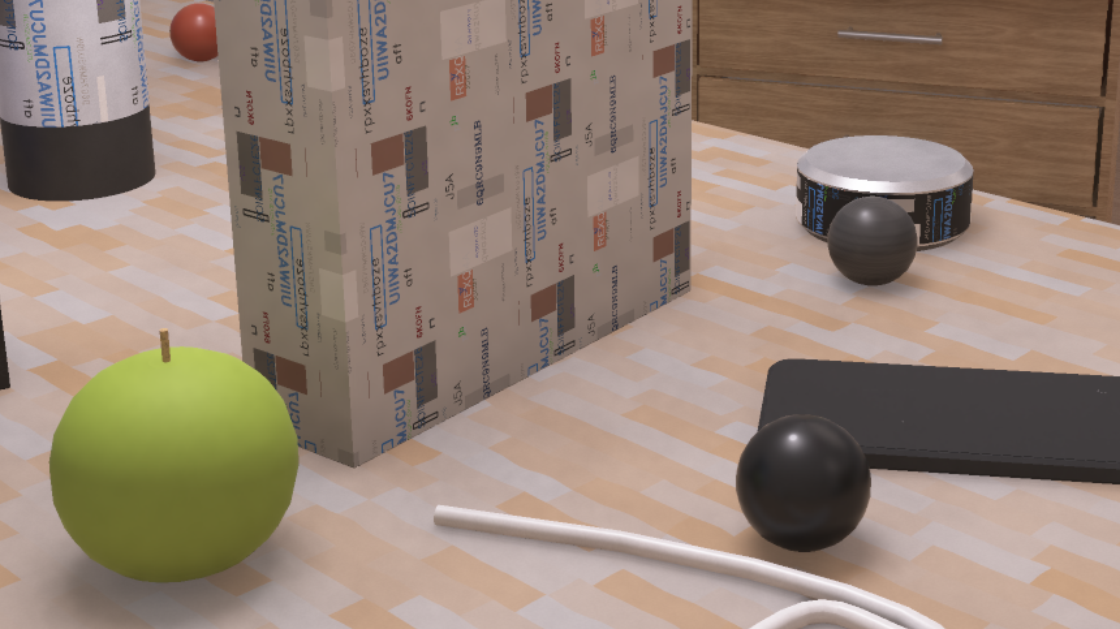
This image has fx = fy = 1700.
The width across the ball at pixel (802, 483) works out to 0.041m.
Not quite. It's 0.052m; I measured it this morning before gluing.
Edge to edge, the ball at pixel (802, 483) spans 0.052m.
